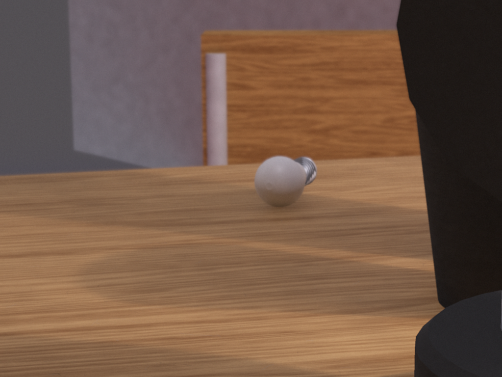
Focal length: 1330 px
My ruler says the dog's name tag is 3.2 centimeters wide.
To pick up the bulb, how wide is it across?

2.7 centimeters

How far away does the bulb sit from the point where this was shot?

73.8 centimeters

